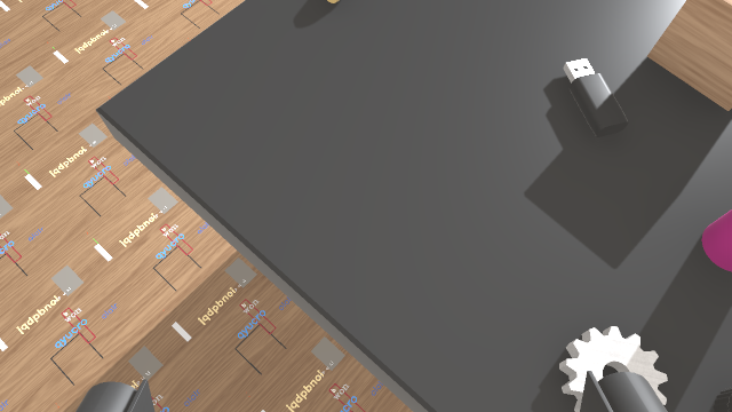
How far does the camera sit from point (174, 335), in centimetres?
about 105 cm
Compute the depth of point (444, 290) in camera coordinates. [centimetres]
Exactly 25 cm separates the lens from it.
25 cm
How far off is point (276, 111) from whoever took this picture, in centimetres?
about 29 cm
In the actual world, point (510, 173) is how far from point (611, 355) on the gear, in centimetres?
about 9 cm
